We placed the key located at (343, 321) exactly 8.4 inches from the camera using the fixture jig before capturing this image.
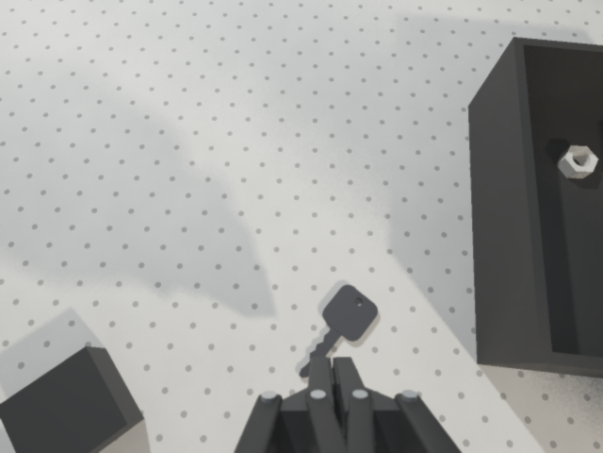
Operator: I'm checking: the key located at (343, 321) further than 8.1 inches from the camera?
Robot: Yep
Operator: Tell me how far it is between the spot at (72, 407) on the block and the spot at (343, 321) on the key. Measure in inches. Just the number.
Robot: 5.3
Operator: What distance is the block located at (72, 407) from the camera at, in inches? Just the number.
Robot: 7.1
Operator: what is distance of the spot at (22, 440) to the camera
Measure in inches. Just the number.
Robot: 7
